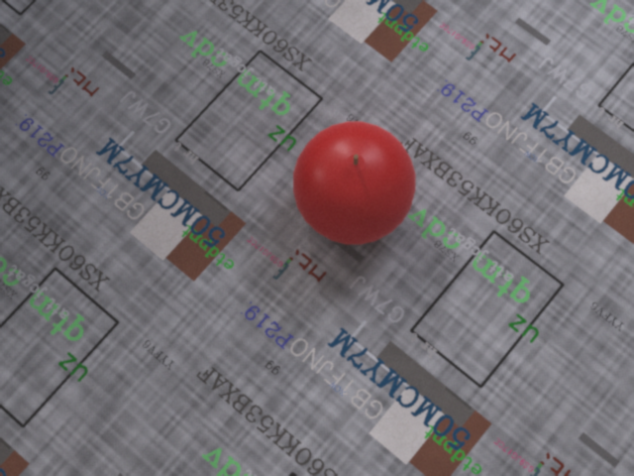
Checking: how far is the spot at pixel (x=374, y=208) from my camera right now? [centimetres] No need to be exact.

61

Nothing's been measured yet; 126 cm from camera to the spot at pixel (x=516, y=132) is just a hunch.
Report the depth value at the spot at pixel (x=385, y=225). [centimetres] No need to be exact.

62

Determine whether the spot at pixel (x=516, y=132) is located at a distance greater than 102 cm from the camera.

No

